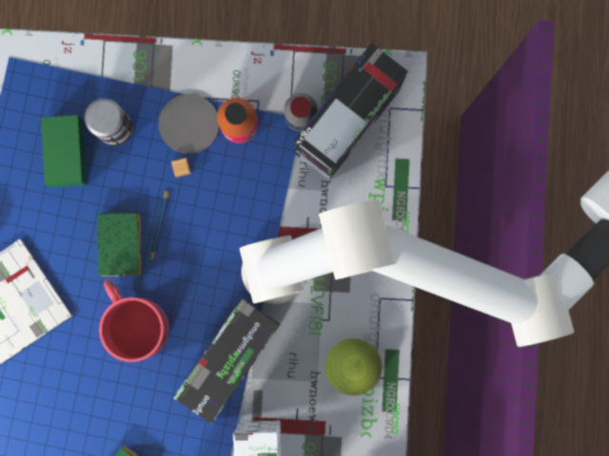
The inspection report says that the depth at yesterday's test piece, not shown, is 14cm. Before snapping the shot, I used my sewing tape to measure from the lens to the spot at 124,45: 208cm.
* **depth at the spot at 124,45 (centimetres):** 208
